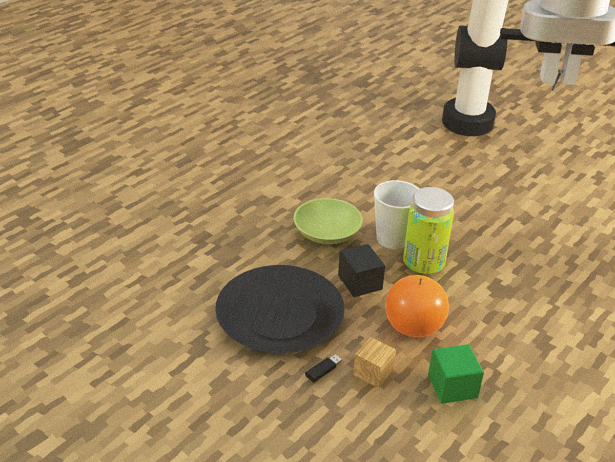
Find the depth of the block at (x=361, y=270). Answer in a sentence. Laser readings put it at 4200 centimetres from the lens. It looks closer to 109.7 centimetres, so I'd double-check that 4200 centimetres.
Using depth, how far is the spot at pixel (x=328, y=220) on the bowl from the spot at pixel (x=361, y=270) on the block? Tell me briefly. Around 17.9 centimetres, point to point.
